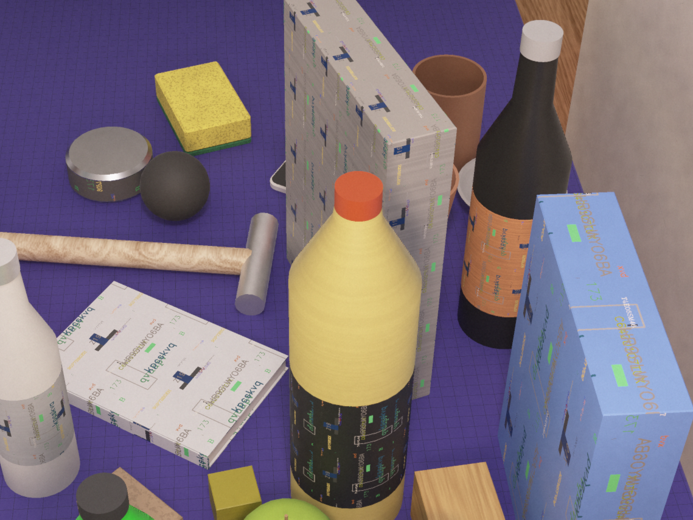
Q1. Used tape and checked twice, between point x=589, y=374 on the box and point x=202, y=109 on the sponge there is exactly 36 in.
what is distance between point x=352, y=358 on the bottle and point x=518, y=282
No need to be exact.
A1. I get 15 in.

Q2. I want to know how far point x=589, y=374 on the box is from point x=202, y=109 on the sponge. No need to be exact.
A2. 36 in

